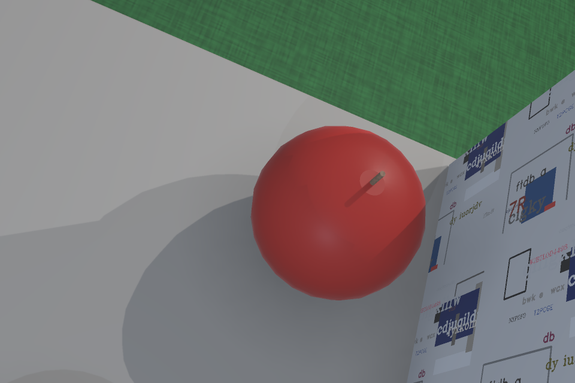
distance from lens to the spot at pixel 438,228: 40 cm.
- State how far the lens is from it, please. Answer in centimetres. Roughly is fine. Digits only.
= 40
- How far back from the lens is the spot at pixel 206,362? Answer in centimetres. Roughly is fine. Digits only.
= 33
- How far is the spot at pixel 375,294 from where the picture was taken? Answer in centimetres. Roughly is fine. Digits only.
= 38
